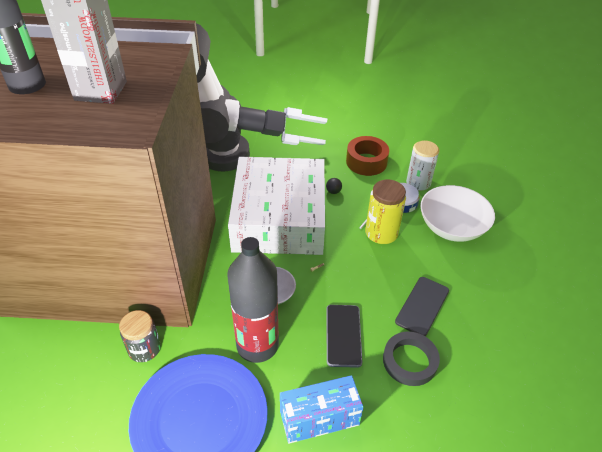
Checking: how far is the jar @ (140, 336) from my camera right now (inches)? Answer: 41.3 in.
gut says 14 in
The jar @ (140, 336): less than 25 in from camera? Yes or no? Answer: No.
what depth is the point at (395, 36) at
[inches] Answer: 81.3 in.
